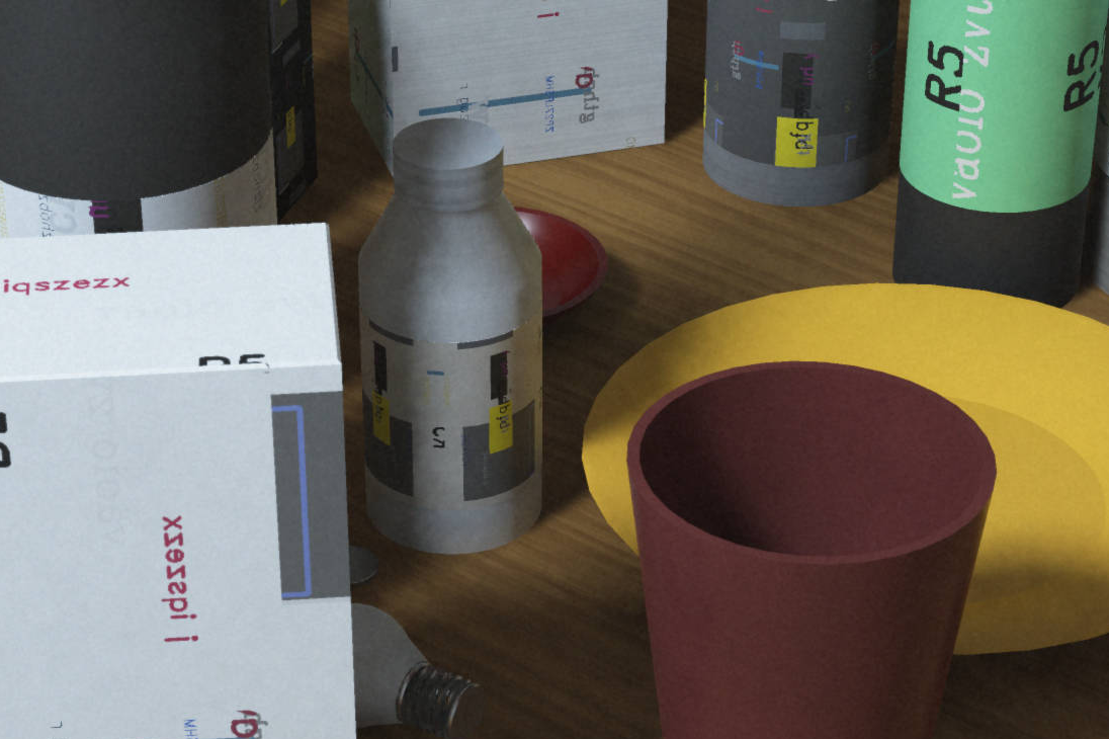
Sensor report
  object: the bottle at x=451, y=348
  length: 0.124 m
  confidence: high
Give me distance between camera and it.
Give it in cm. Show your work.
Physical span = 12.4 cm (from the question)
Endpoints: (450, 117), (450, 553)
Span in the image = 553 - 117 = 436 px
Focal length ≈ 3170 px
Distance = focal length * physical span / span in the image = 3170 * 12.4 / 436 = 90.2 cm
